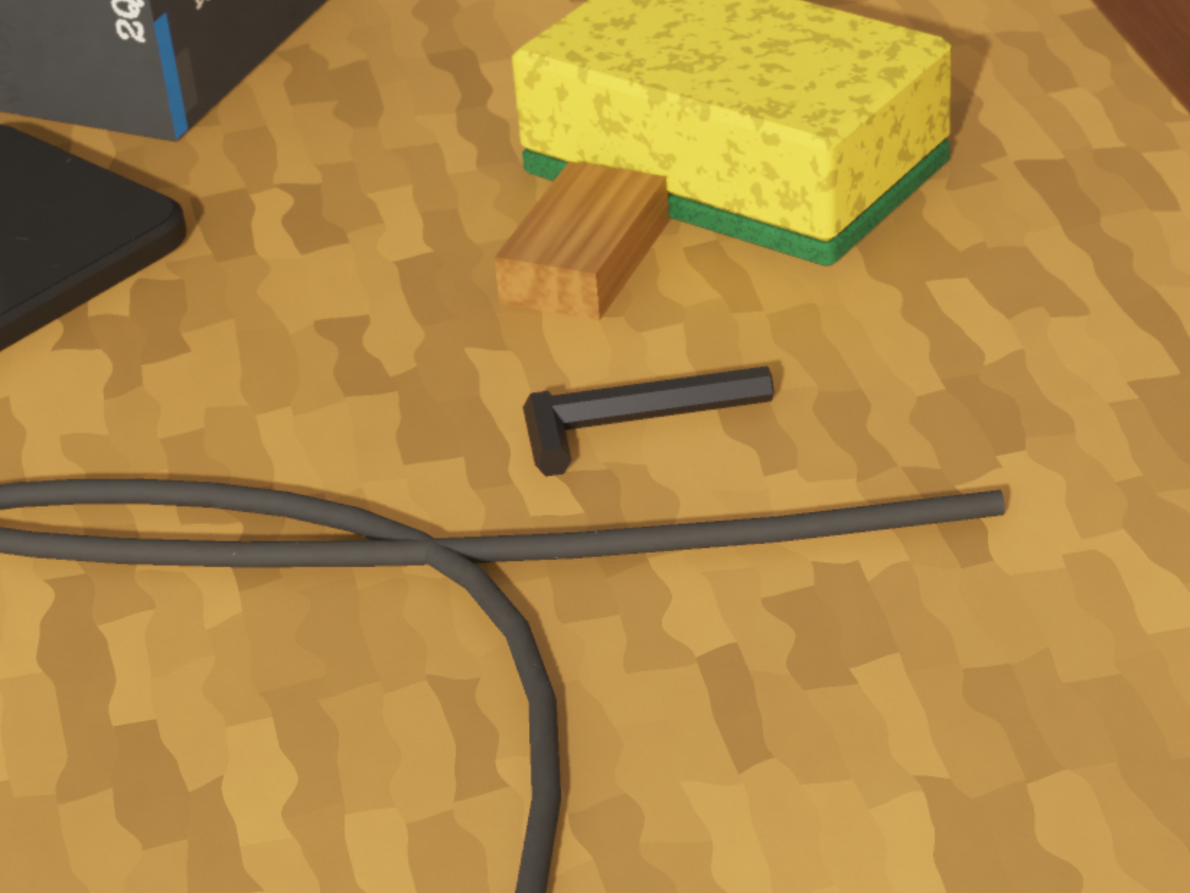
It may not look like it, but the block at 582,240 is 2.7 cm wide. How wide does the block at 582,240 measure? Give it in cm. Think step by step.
Physical size ~ 2.7 cm, as given
Answer: 2.7 cm
